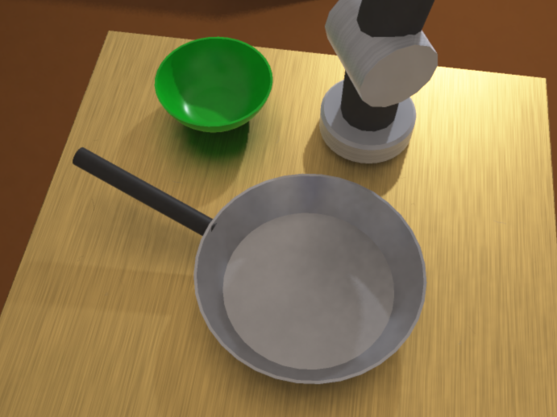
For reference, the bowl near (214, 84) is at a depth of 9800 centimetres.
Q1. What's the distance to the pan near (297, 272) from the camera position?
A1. About 73.7 centimetres.

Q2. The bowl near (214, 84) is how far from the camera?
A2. About 87.7 centimetres, going by the photo. Is 9800 centimetres a typo?

